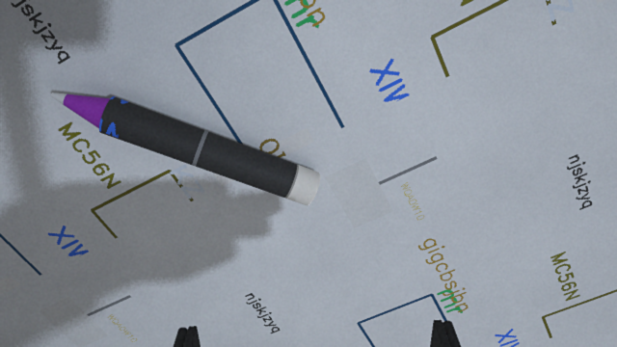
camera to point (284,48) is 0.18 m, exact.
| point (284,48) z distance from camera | 0.18 m. |
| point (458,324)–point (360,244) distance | 0.076 m. |
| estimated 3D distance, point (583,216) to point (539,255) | 0.027 m. |
